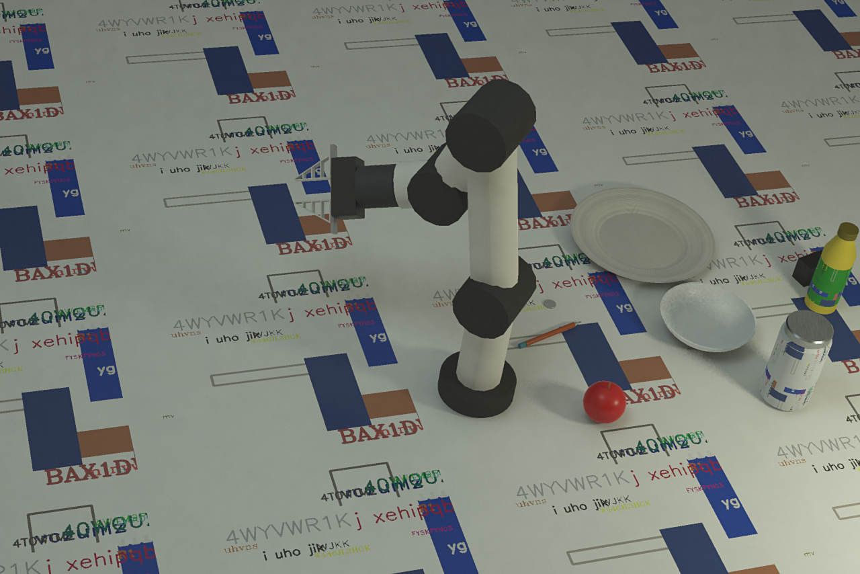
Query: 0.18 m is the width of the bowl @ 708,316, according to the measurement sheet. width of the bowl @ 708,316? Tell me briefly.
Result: According to the information above, 0.18 m.
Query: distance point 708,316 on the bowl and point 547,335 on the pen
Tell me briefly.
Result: 0.33 m
